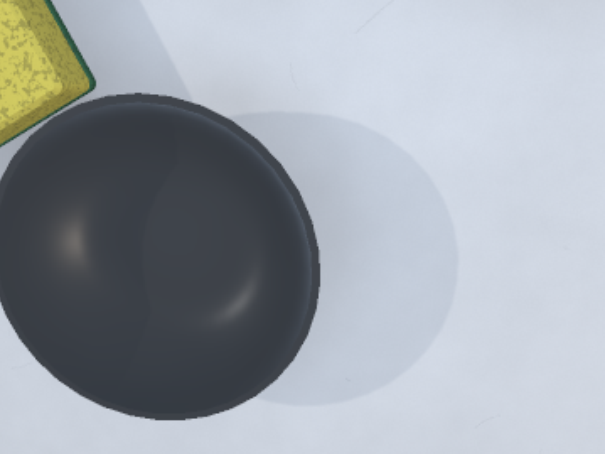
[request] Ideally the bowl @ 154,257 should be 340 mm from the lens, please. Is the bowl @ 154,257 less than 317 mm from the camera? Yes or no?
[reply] yes
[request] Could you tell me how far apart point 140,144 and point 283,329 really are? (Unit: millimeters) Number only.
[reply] 93
